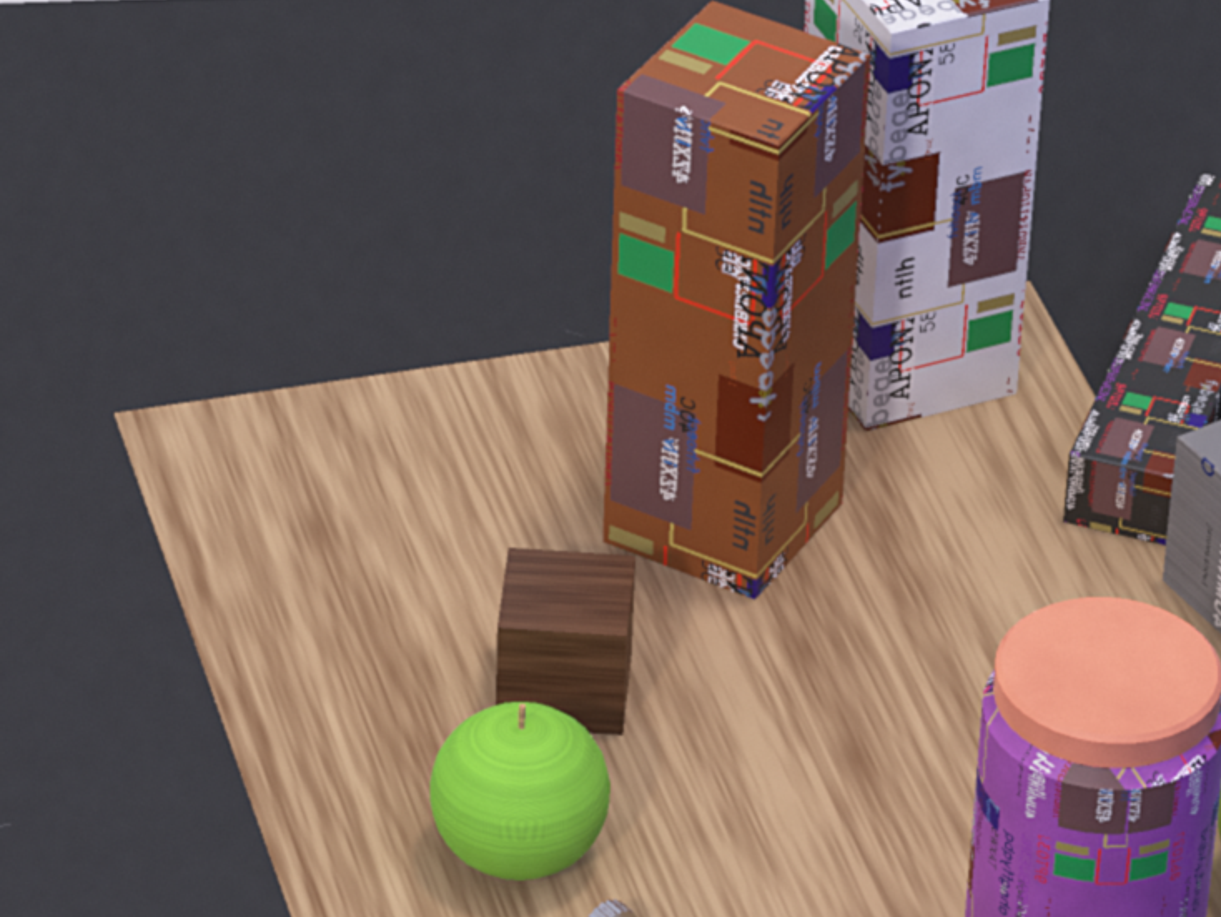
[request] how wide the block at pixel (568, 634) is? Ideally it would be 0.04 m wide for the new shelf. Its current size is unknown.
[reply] around 0.05 m
